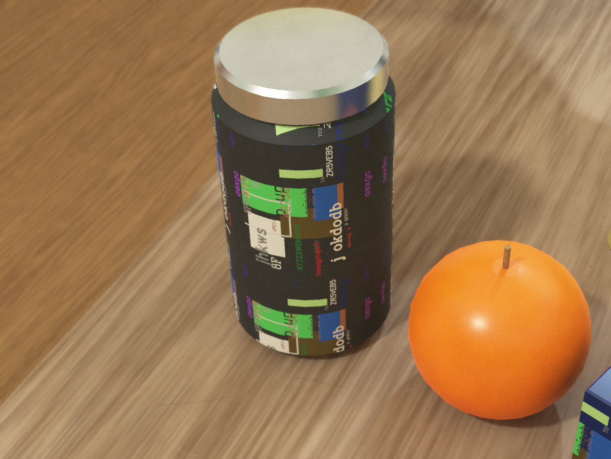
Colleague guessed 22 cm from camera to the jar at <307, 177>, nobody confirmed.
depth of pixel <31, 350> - 171 cm
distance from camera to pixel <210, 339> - 47 cm
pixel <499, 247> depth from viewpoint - 41 cm
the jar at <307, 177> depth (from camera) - 39 cm
